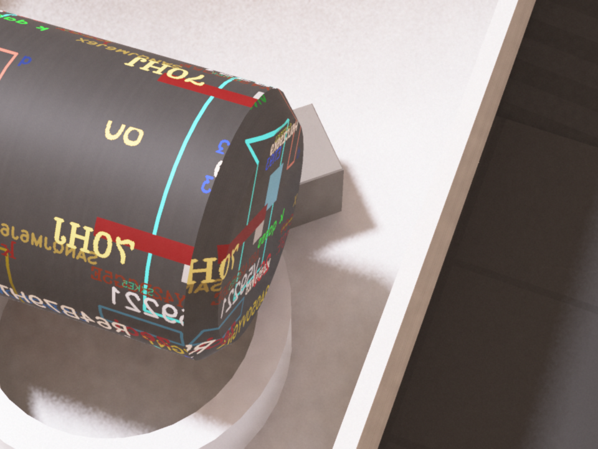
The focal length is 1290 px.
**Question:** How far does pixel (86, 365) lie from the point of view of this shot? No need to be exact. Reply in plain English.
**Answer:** 0.37 m from the camera.

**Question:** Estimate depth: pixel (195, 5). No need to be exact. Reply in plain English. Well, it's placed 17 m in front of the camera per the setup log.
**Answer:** About 0.43 m, going by the photo. Is 17 m a typo?

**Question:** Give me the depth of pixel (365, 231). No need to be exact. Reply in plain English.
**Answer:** 0.39 m from the camera.

